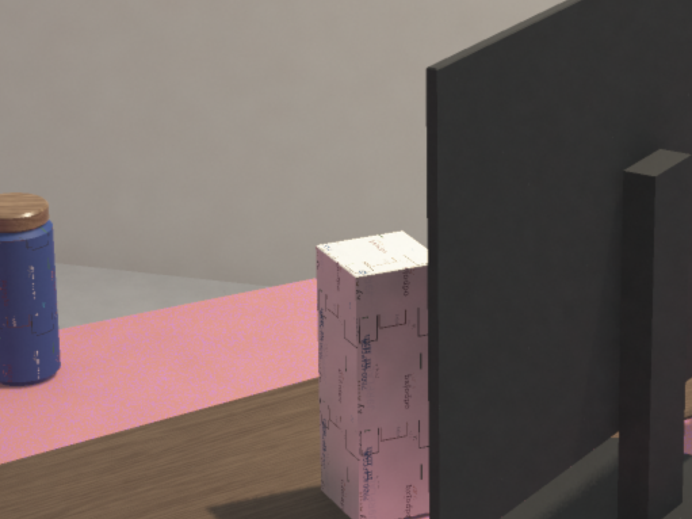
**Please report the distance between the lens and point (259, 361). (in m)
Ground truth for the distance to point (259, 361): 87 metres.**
It looks closer to 2.5 metres, so I'd double-check that 87 metres.

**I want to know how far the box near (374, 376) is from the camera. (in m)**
Approximately 2.15 metres

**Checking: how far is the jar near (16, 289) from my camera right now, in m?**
Approximately 2.42 metres

